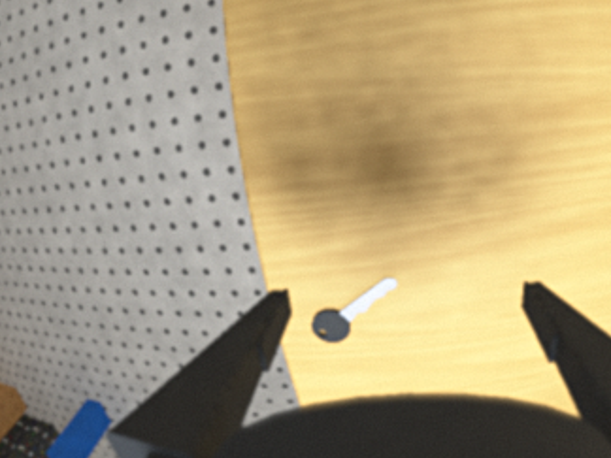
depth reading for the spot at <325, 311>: 20.7 centimetres
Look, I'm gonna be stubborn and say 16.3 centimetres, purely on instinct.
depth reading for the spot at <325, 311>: 20.7 centimetres
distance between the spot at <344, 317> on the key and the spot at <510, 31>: 15.5 centimetres
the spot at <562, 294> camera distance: 18.6 centimetres
